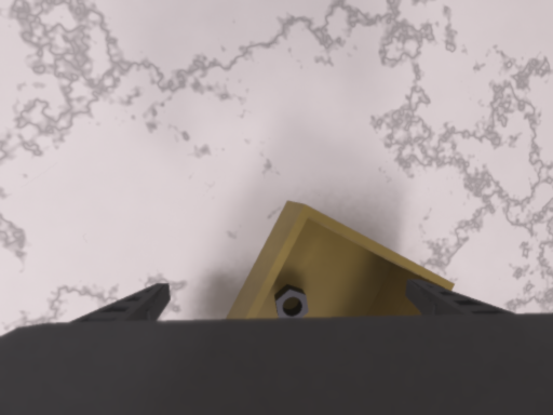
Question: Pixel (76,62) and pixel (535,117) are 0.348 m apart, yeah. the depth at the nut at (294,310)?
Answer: 0.185 m

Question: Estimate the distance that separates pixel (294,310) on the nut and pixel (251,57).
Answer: 0.183 m

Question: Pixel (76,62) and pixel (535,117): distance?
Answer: 0.348 m

